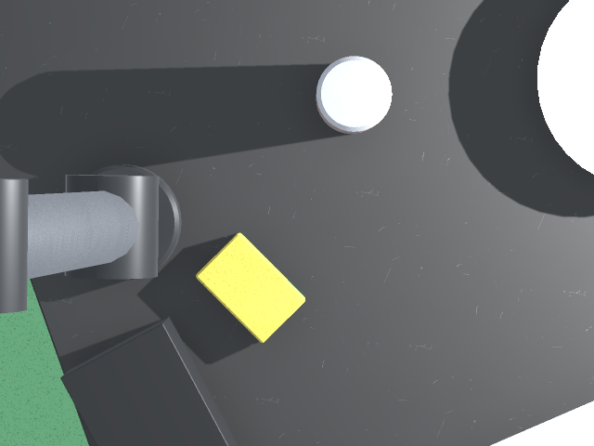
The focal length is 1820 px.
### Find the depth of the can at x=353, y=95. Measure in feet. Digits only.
5.2

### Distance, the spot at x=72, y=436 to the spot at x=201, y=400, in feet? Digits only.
2.7

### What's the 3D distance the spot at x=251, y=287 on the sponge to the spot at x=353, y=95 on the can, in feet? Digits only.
0.7

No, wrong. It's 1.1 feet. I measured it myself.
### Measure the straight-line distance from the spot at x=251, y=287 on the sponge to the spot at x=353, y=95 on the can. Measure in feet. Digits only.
1.1

